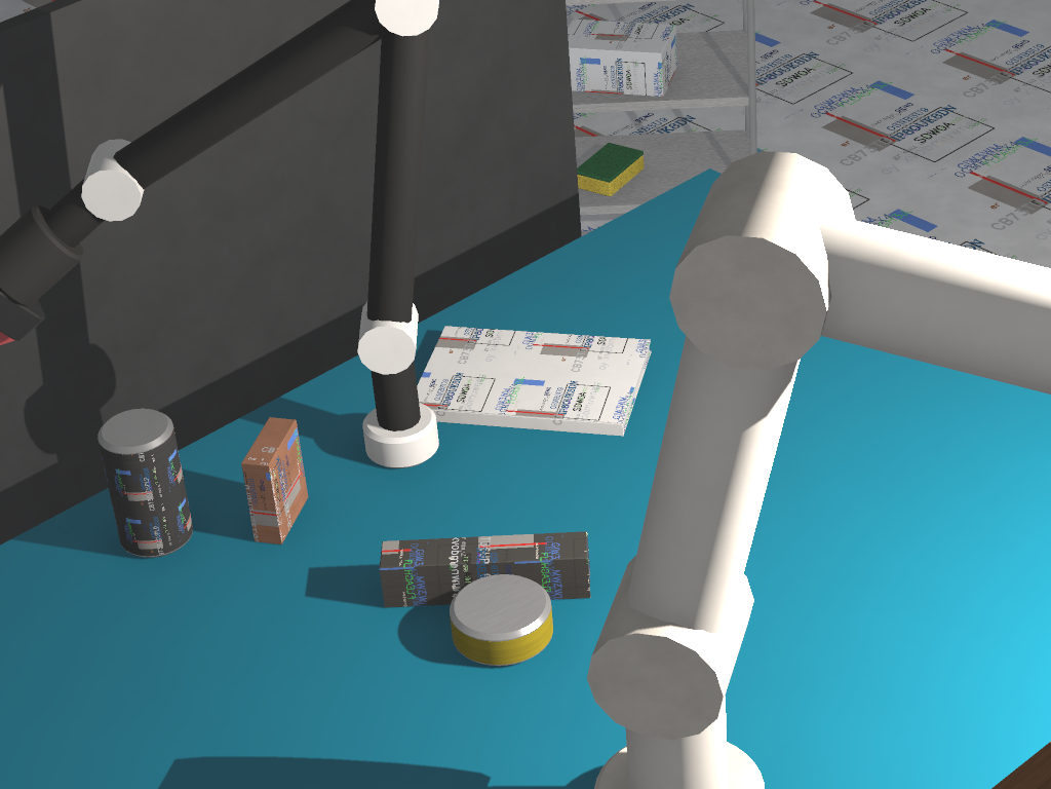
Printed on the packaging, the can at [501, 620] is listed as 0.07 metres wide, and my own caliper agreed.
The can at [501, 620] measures 0.07 metres across.
